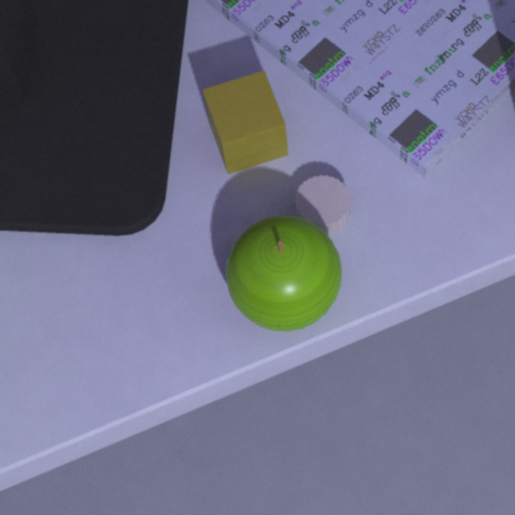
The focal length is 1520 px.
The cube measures 4 cm across.
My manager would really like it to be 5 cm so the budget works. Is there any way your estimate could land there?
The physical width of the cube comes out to 4 cm.
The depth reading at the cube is 88 cm.
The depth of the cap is 89 cm.
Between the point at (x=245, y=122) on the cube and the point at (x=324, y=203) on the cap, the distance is 7 cm.
